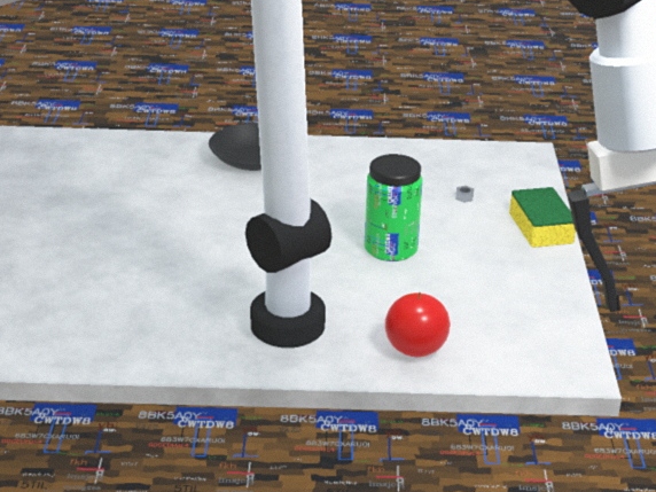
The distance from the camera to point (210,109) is 4.05 meters.
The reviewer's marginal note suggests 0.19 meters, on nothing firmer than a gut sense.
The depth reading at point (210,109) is 4.05 meters.
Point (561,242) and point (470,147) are 0.31 meters apart.
